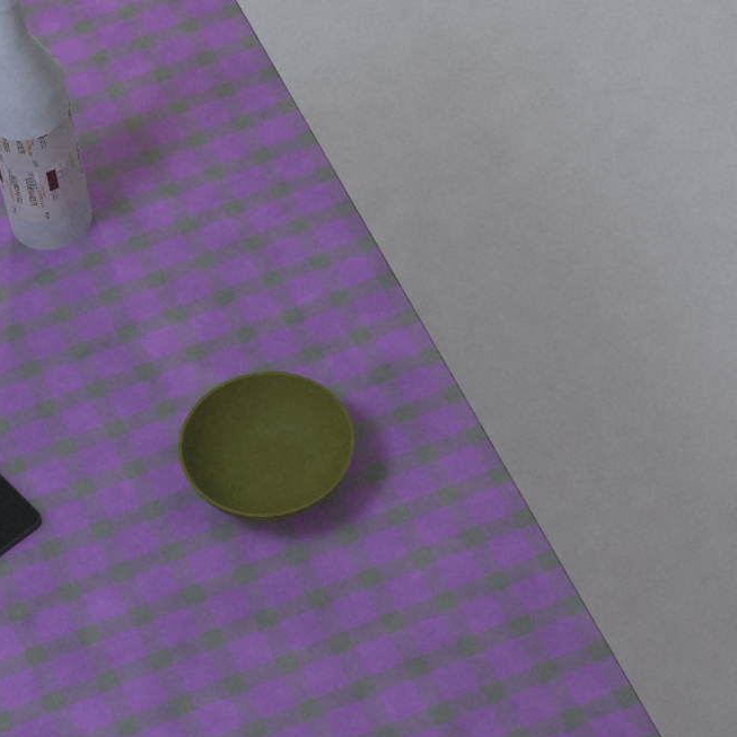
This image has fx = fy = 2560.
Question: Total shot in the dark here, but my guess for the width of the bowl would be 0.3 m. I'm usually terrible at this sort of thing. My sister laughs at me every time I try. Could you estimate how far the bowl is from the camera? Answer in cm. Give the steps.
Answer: Real size ≈ 14.6 cm
Endpoints: (178, 446), (353, 446)
Apparent size = 353 - 178 = 175 px
Depth = focal length * real size / apparent size = 2560 * 14.6 / 175 = 213.6 cm
